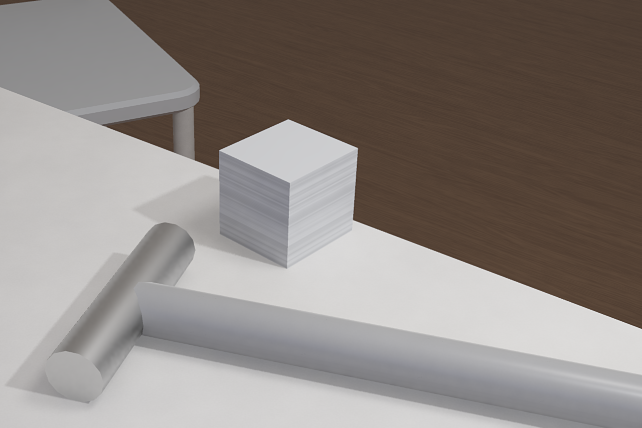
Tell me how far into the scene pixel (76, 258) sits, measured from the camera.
53.7 centimetres

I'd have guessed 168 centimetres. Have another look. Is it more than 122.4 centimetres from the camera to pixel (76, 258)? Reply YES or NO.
NO

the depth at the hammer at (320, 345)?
45.1 centimetres

